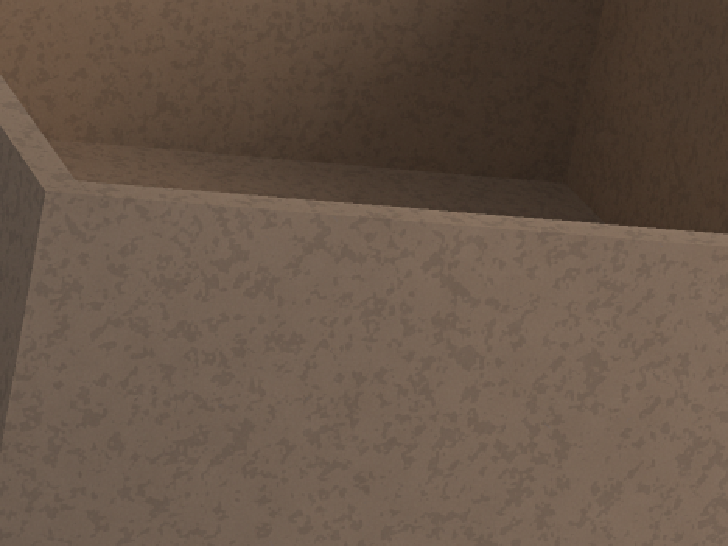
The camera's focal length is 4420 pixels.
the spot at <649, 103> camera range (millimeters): 1377
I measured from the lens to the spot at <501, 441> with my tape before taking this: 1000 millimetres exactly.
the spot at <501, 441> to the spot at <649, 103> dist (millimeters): 379
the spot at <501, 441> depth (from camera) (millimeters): 1000
